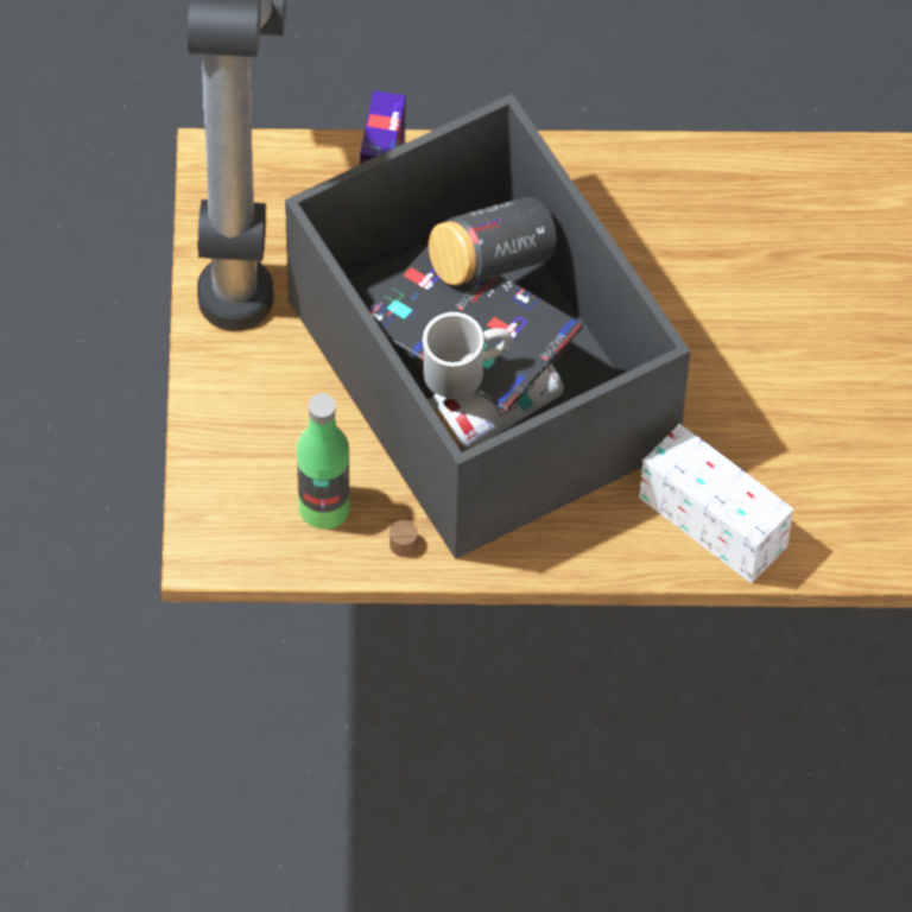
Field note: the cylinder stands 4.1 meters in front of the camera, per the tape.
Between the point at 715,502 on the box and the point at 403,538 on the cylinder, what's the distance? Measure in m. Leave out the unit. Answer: 0.28
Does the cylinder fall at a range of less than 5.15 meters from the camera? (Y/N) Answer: Y
